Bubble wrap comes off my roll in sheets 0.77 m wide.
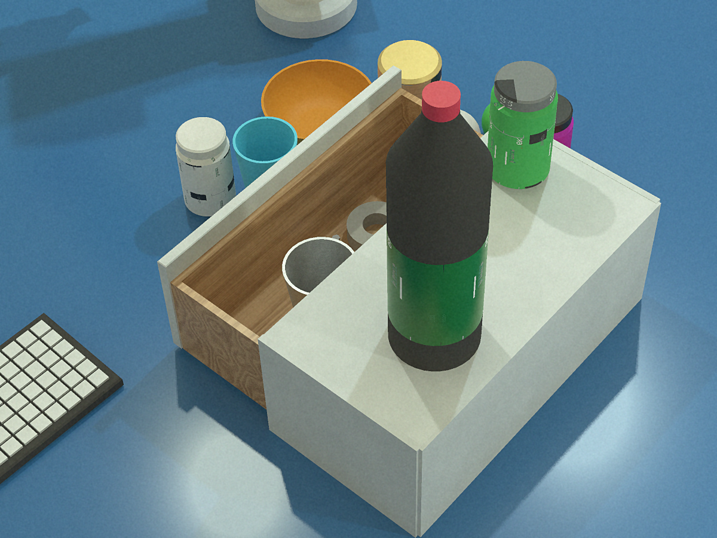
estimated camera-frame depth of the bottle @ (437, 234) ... 1.21 m
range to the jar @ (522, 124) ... 1.42 m
